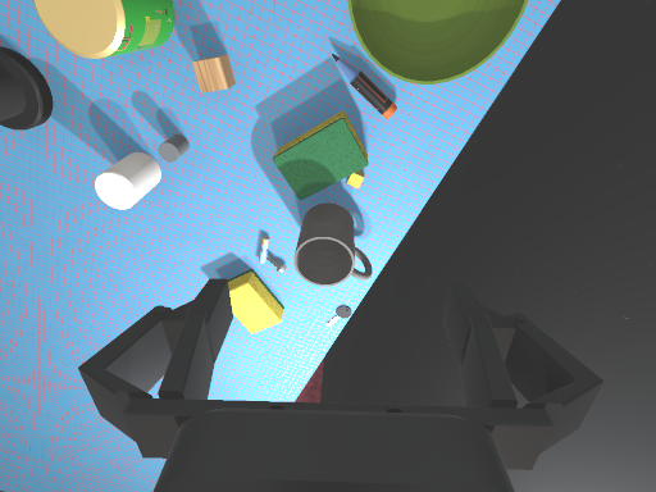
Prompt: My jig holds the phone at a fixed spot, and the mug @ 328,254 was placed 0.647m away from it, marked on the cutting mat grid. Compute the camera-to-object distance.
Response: 0.647m

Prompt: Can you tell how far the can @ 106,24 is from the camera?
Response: 0.374m

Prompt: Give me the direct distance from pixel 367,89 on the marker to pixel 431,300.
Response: 1.033m

